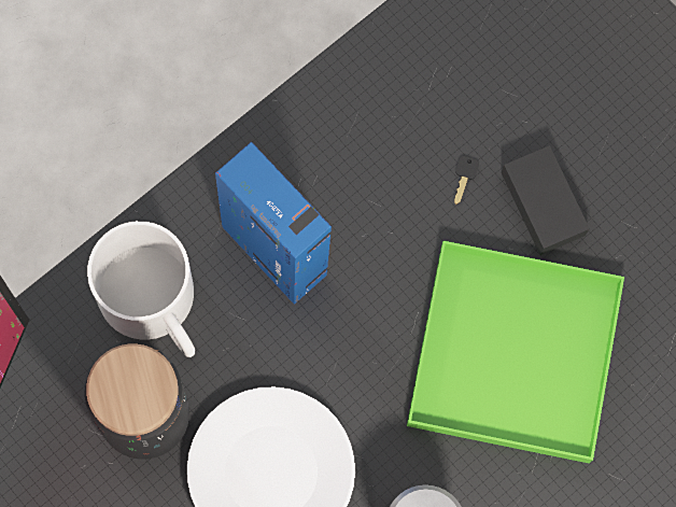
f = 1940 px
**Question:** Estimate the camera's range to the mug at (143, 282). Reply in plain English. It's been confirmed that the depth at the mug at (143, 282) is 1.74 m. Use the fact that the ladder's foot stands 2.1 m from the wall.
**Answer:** 1.74 m, going by the figure you gave.

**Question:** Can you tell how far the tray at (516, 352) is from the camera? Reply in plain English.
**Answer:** The depth is 1.74 m.

